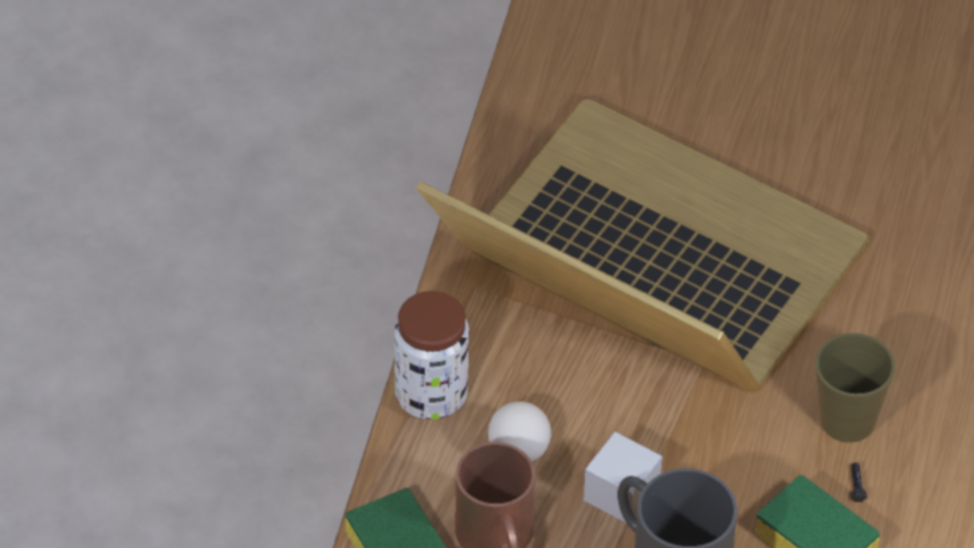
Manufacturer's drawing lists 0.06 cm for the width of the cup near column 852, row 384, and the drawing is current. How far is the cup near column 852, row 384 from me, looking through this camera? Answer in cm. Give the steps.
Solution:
0.06 cm can't be right, so I'll go by the picture.
Physical size ≈ 6.4 cm
Opposite edges: (817, 388), (888, 388)
Size in pixels = 888 − 817 = 71 px
Focal length ≈ 4650 px
Depth = focal length × physical size ÷ size in pixels = 4650 × 6.4 ÷ 71 = 419.2 cm
